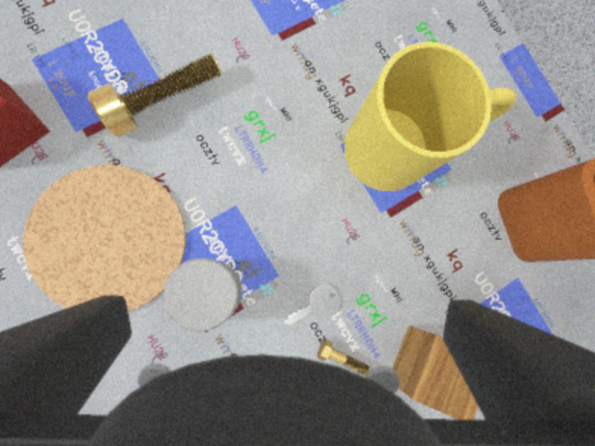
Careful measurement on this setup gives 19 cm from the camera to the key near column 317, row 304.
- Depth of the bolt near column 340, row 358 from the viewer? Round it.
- 18 cm.
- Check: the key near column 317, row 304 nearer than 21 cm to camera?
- Yes.
